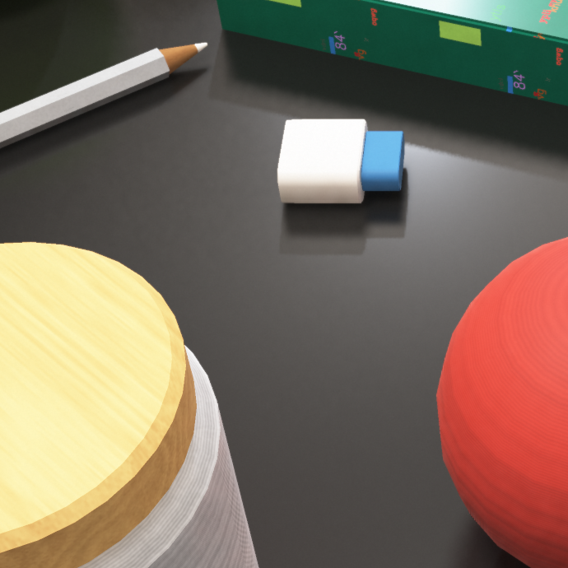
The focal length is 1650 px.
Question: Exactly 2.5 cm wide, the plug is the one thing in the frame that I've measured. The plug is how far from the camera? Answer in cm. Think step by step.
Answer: Actual size ≈ 2.5 cm (as stated)
Opposite edges: (279, 161), (403, 161)
Size in the image = 403 - 279 = 124 px
Distance from the camera = focal length * actual size / size in the image = 1650 * 2.5 / 124 = 33.3 cm
